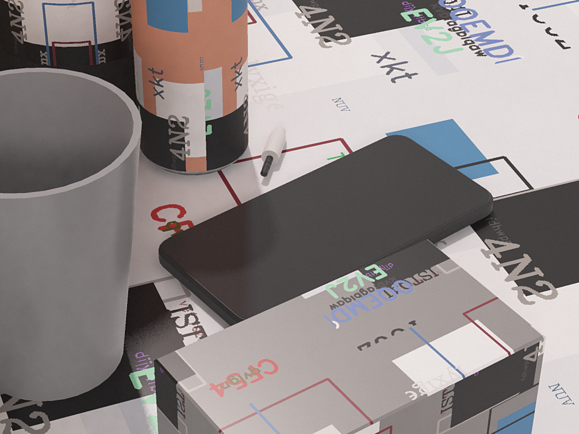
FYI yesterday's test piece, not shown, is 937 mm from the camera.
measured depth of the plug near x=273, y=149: 733 mm.
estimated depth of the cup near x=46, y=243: 548 mm.
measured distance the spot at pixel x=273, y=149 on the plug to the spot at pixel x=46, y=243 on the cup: 205 mm.
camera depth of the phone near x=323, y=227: 685 mm.
